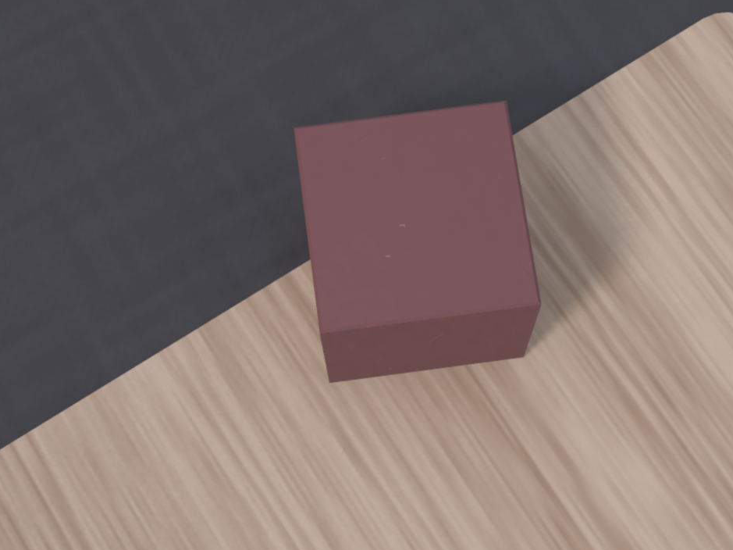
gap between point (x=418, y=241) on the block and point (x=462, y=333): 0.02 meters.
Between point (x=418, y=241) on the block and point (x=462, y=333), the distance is 0.02 meters.
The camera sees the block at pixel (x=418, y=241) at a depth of 0.25 meters.
